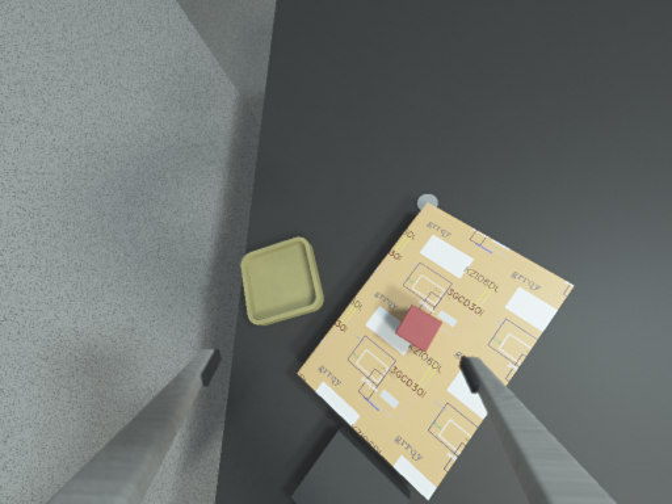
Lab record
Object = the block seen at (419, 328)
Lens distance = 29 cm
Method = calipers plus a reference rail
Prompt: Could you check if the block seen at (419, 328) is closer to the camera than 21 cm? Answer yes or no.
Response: No

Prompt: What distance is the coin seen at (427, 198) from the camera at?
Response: 39 cm

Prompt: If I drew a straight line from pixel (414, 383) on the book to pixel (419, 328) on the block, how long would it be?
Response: 6 cm

